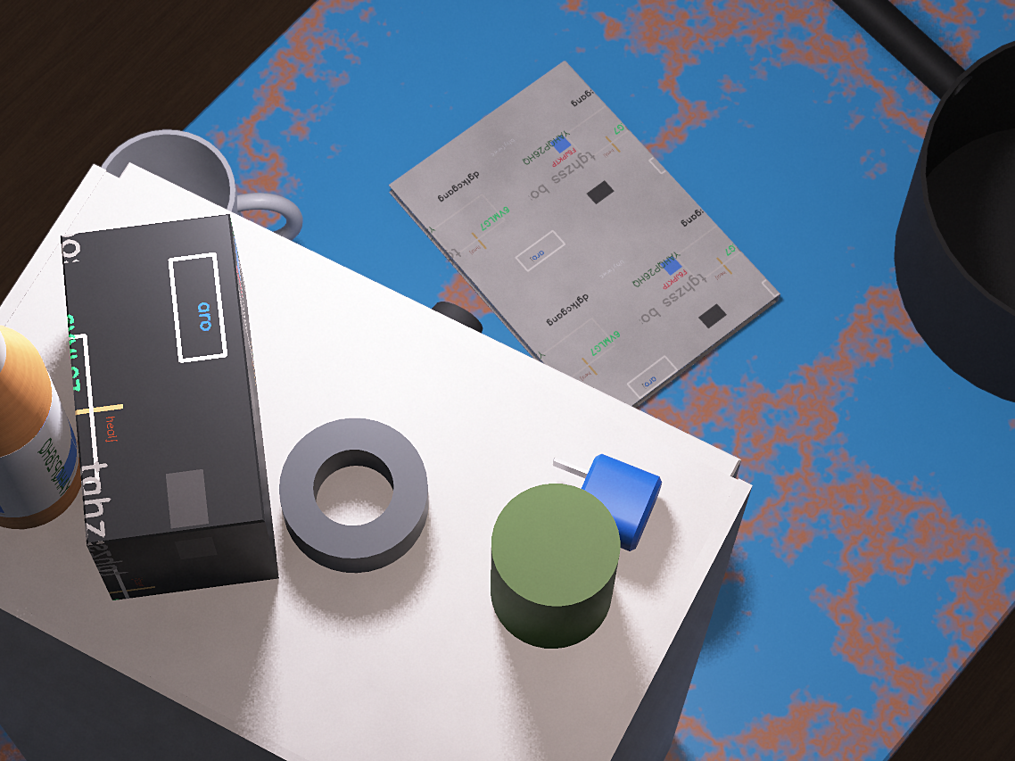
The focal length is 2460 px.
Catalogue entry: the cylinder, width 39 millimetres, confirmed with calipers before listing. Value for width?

39 millimetres

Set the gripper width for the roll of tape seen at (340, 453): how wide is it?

About 49 millimetres

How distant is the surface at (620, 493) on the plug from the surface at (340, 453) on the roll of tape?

About 93 millimetres

